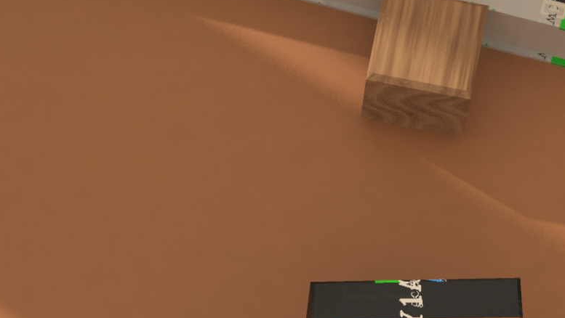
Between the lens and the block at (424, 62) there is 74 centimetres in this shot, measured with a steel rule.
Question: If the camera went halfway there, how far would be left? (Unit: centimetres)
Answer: 37 centimetres

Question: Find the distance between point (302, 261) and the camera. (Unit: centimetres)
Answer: approximately 74.5 centimetres

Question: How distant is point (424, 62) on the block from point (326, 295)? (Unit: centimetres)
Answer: approximately 6.4 centimetres

